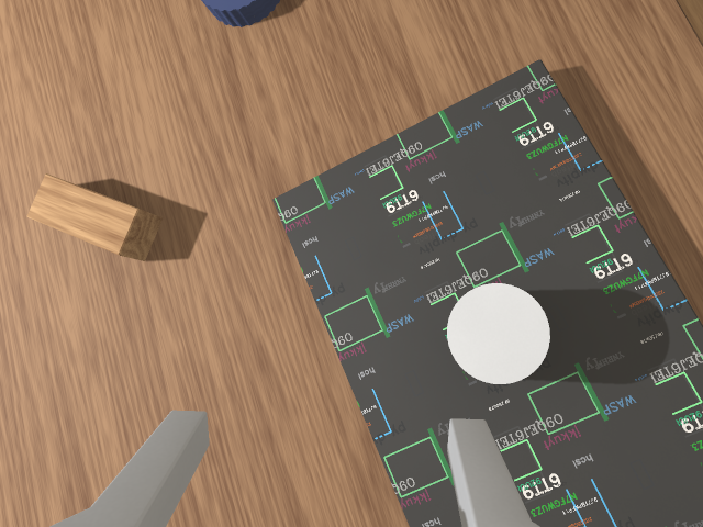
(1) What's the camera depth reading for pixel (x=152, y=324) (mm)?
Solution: 296 millimeters.
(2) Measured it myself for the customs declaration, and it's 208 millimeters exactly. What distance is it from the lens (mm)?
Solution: It's 208 millimeters away.
